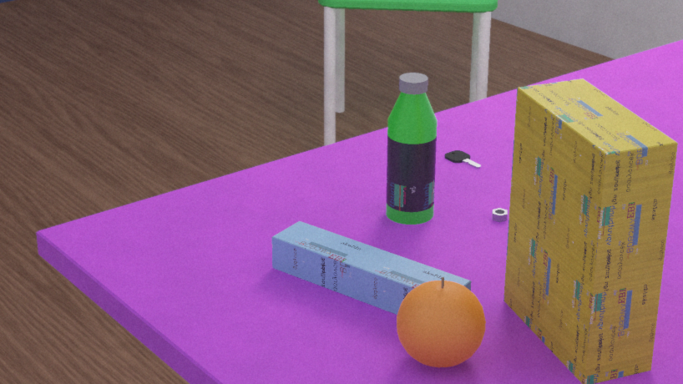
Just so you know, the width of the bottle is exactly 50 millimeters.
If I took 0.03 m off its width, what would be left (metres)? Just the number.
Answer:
0.02
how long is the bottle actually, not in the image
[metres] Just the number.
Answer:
0.16
